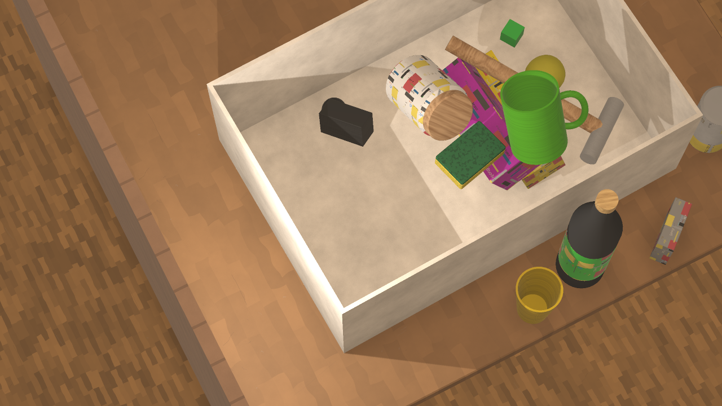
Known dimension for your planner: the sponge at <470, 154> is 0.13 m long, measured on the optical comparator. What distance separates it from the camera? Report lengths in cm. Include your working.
Actual size = 13.0 cm (given)
Opposite edges: (446, 174), (493, 134)
Size in pixels = sqrt((493 - 446)**2 + (174 - 134)**2) = 62 px
Focal length ~ 1640 px
Depth = focal length * actual size / size in pixels = 1640 * 13.0 / 62 = 343.9 cm
